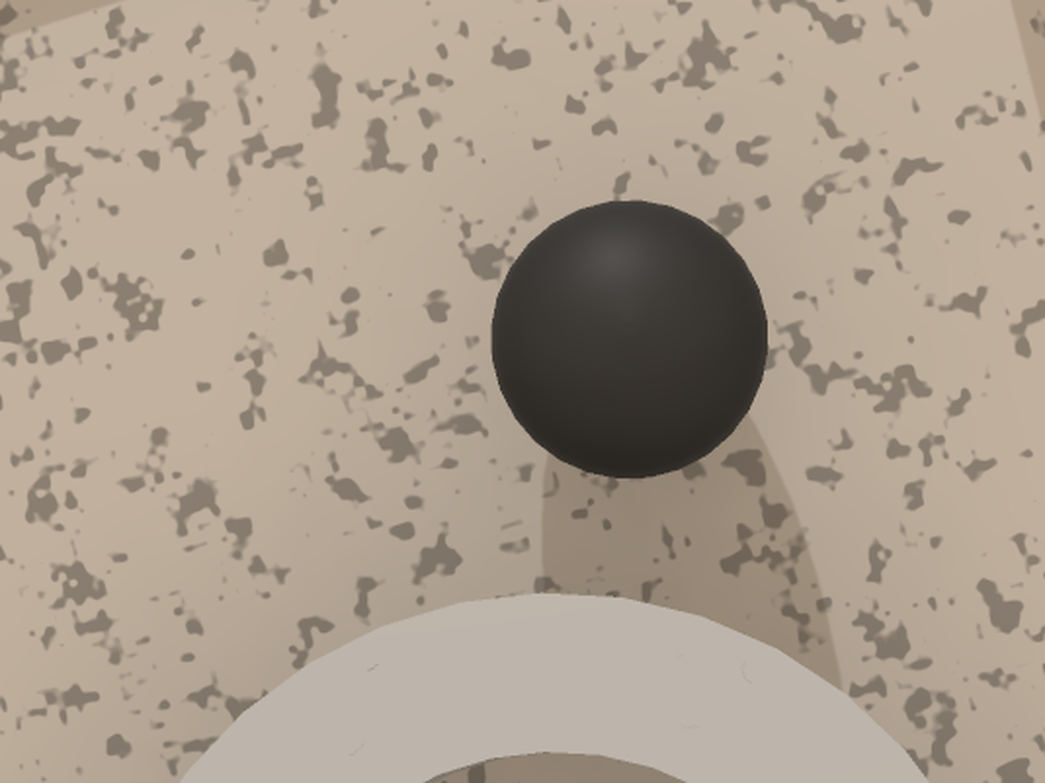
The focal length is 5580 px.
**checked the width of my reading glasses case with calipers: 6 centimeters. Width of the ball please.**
3.5 centimeters

